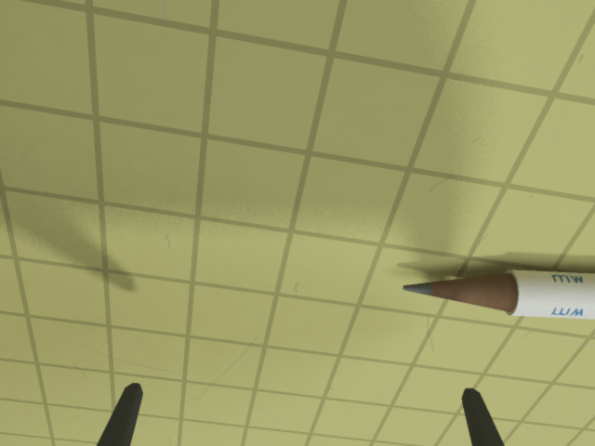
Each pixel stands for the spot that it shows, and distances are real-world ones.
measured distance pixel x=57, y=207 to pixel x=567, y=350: 14.8 cm
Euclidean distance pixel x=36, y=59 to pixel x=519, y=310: 12.2 cm
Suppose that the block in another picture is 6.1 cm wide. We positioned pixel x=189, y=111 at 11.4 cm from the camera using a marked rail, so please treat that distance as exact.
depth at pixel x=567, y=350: 16.2 cm
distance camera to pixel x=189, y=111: 11.4 cm
